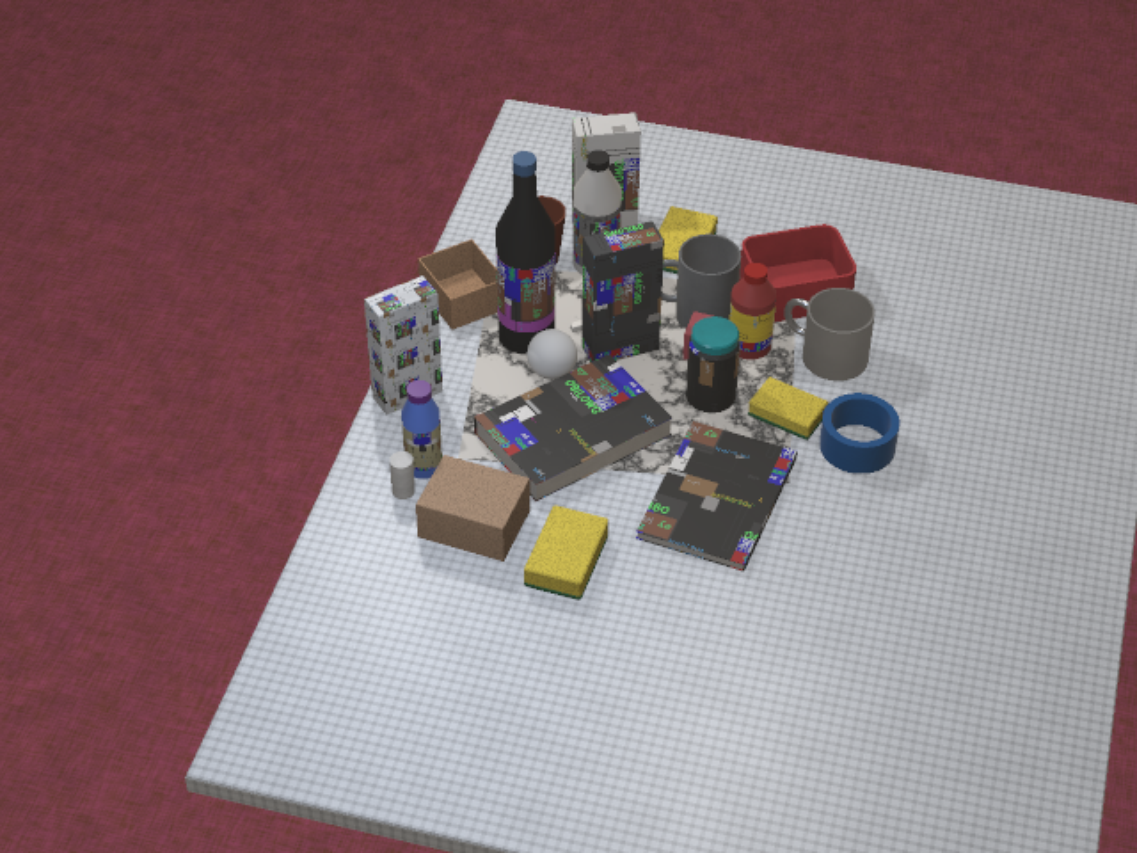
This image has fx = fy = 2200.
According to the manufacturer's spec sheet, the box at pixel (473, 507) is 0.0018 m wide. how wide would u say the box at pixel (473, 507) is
About 0.13 m, going by the photo. Is 0.0018 m a typo?
